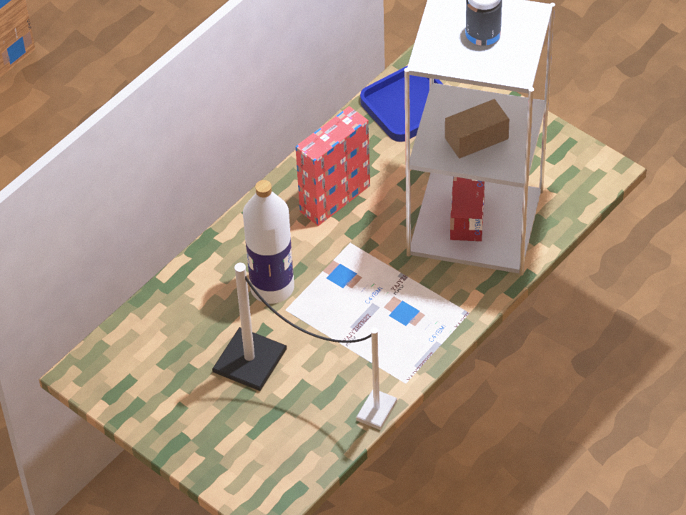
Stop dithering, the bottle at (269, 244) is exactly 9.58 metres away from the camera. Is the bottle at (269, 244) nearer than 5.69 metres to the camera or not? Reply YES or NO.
NO.

